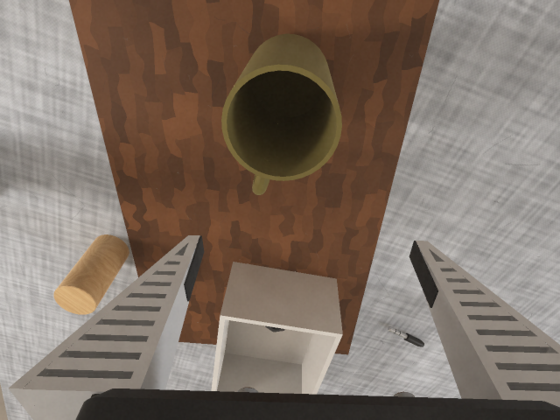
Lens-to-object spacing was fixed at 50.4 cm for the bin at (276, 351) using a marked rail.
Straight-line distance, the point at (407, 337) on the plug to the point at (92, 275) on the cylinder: 38.9 cm.
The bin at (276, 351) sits 50.4 cm from the camera.
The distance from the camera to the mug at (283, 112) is 30.9 cm.
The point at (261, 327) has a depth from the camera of 47.6 cm.
